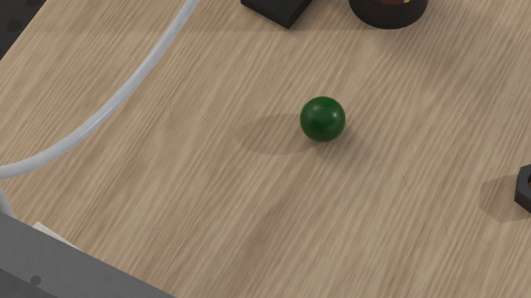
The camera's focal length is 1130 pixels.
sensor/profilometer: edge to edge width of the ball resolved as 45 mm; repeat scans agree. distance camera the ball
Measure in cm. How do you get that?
Physical size ≈ 4.5 cm (your figure)
Edge pixels: (300, 119), (345, 119)
Size in pixels = 345 − 300 = 45 px
Distance = focal length × physical size ÷ size in pixels = 1130 × 4.5 ÷ 45 = 113.0 cm
